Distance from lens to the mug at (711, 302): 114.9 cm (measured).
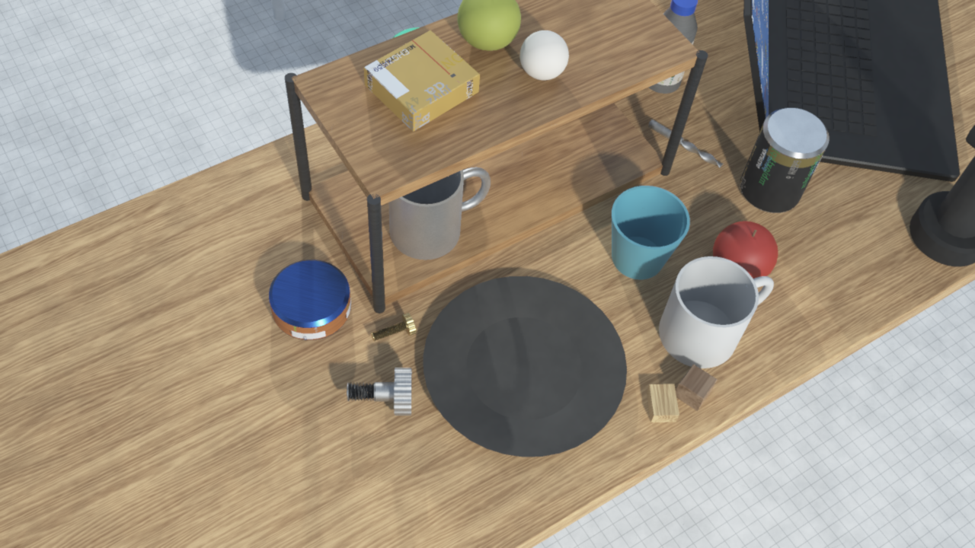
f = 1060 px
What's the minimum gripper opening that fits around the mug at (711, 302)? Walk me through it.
Depth = 114.9 cm (given)
Opposite edges: (669, 296), (745, 328)
Apparent size = √((745 - 669)² + (328 - 296)²) = 82 px
Physical size = depth · apparent size / focal length = 114.9 · 82 / 1060 = 8.9 cm
